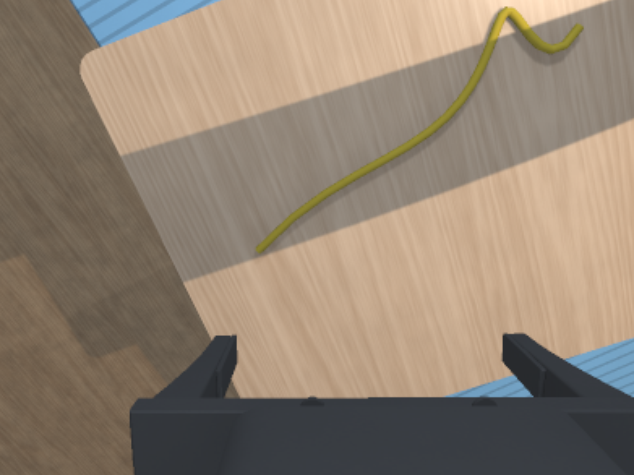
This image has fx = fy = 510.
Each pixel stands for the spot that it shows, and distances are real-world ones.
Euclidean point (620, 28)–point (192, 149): 33.3 centimeters
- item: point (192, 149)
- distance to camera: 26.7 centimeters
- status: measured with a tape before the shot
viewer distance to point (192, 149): 26.7 centimeters
